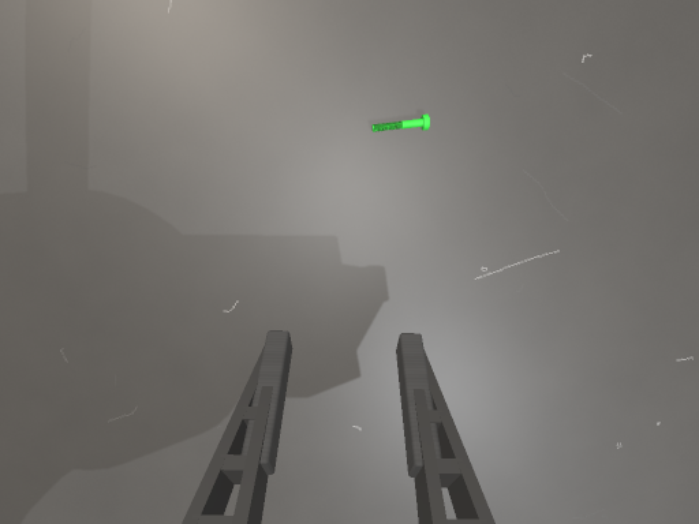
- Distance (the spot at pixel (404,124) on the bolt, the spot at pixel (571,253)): 89mm
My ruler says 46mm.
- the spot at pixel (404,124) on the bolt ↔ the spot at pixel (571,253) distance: 46mm
